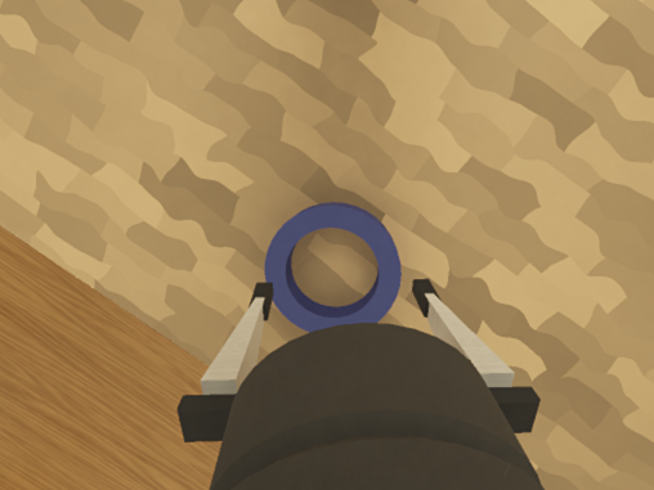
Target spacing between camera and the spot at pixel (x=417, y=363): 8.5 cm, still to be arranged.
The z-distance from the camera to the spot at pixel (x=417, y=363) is 7.7 cm.
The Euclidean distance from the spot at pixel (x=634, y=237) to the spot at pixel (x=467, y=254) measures 12.6 cm.
